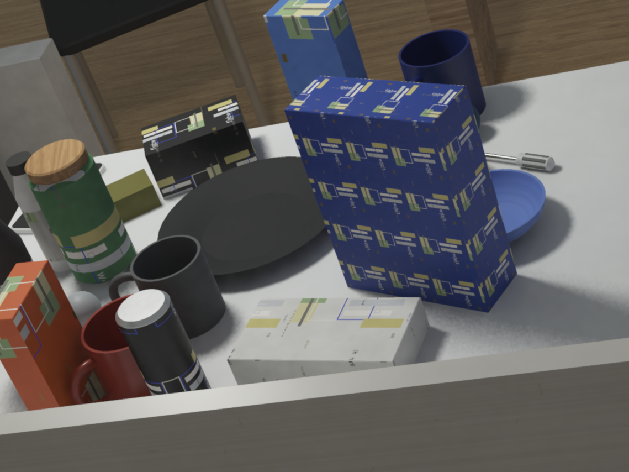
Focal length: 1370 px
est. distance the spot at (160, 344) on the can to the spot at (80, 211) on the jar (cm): 30
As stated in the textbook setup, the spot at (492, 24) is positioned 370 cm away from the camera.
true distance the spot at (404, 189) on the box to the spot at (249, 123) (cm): 242
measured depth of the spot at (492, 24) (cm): 370
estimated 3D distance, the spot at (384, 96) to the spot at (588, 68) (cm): 45
